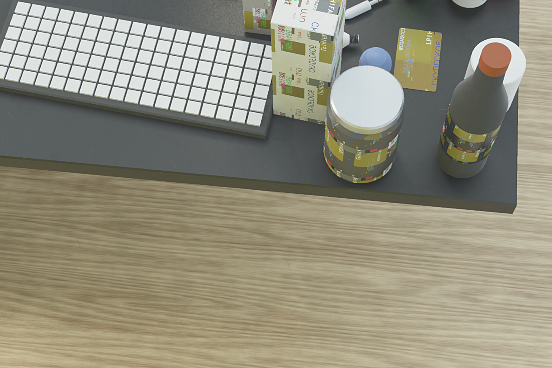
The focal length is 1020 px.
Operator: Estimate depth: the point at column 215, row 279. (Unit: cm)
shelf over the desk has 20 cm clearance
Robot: 190 cm
